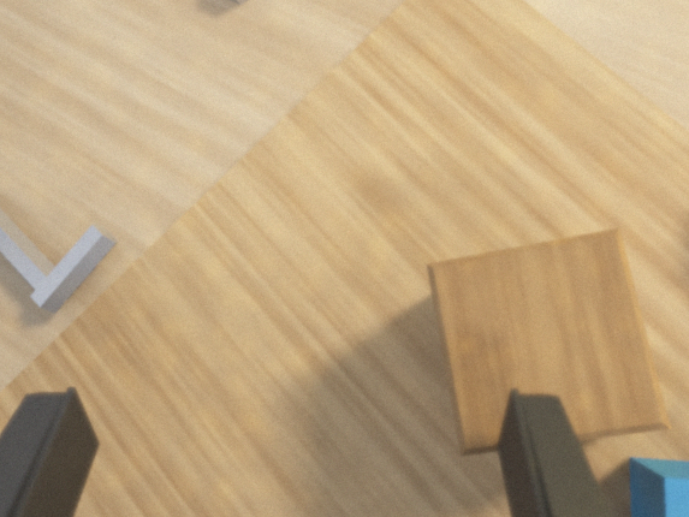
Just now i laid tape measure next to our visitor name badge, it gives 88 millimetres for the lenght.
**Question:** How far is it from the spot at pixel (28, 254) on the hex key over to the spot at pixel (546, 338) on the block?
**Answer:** 143 millimetres

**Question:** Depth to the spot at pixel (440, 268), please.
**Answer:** 123 millimetres

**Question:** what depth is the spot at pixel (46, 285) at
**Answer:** 177 millimetres

